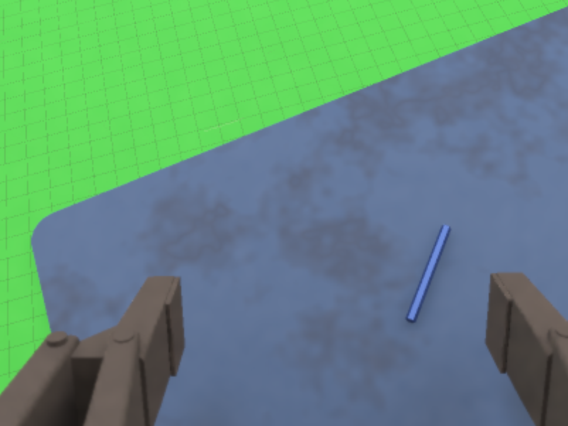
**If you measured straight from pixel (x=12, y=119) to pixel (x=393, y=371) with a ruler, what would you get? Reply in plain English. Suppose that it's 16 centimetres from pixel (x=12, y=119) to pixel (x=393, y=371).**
16 centimetres

